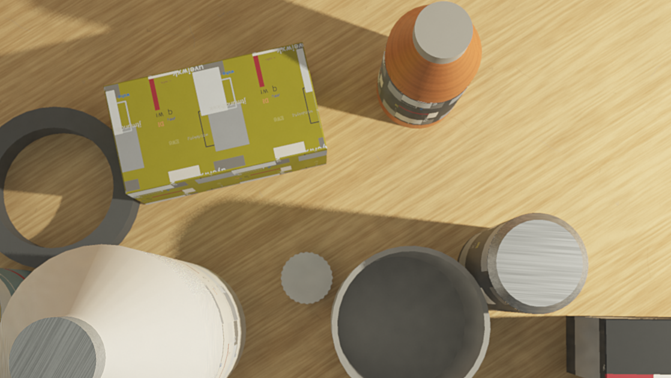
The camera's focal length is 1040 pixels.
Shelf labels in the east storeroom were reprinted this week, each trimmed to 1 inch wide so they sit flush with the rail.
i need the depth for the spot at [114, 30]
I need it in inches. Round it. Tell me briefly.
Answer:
It's 27 inches away.
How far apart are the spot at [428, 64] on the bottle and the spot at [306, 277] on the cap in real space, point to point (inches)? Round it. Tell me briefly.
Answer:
The distance is about 7 inches.
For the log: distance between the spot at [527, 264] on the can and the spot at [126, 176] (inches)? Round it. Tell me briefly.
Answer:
roughly 9 inches
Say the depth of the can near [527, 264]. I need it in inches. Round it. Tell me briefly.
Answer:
The camera is 21 inches from the can near [527, 264].
